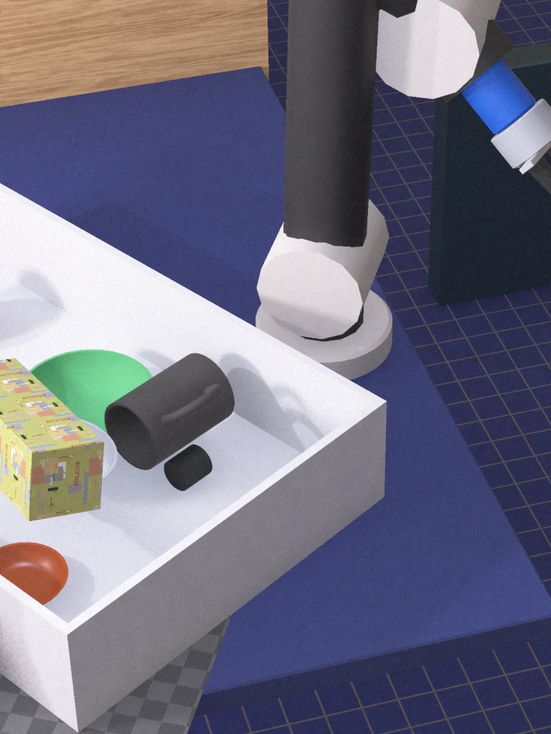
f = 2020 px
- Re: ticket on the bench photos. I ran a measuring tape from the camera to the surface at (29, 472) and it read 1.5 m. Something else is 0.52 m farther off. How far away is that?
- 2.02 m
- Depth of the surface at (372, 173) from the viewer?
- Roughly 3.13 m
